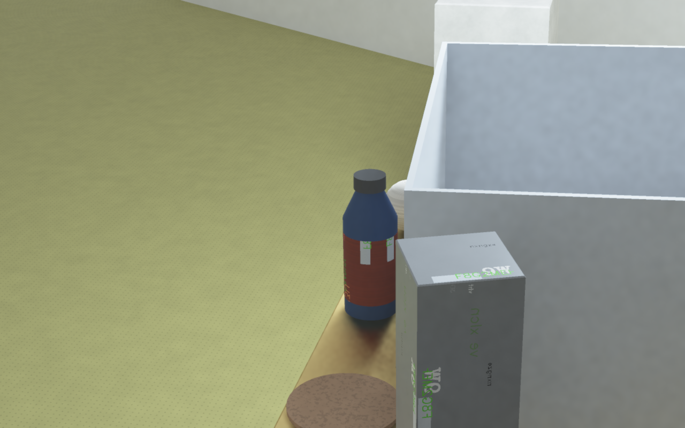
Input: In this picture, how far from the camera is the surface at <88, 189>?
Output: 3518 millimetres, roughly.
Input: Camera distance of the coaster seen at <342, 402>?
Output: 954 millimetres or so.
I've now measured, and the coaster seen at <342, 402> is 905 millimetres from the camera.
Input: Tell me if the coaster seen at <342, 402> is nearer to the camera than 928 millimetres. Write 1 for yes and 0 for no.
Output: 1
